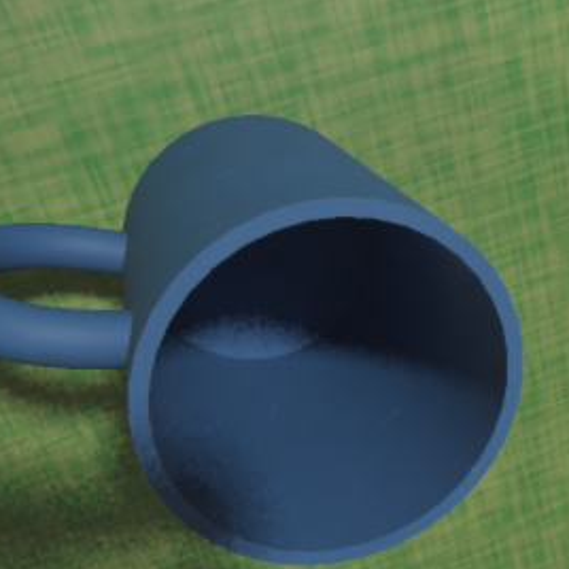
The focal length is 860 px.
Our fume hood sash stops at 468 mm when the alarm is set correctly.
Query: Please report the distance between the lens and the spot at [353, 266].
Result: 231 mm, roughly.
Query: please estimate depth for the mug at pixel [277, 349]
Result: I'd say 235 mm.
